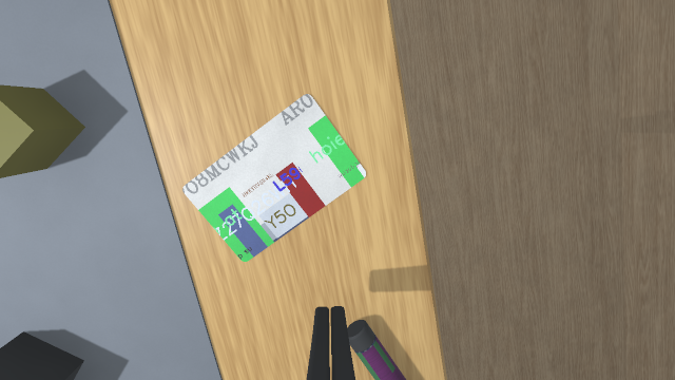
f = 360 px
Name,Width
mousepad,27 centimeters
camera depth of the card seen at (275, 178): 19.2 centimeters
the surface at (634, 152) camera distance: 102.7 centimeters
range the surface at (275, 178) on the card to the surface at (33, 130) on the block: 10.5 centimeters
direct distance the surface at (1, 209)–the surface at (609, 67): 125.7 centimeters
